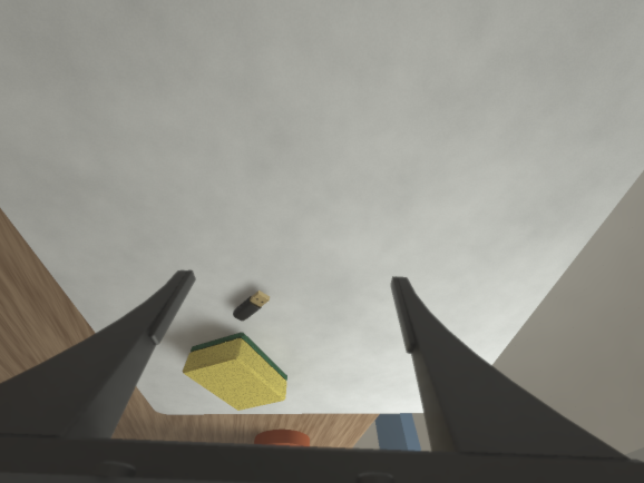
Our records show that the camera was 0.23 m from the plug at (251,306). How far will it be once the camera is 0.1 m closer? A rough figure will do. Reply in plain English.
That comes to 0.13 m.
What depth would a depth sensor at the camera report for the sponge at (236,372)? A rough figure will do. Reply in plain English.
0.26 m.
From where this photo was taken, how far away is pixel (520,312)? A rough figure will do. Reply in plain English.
0.26 m.
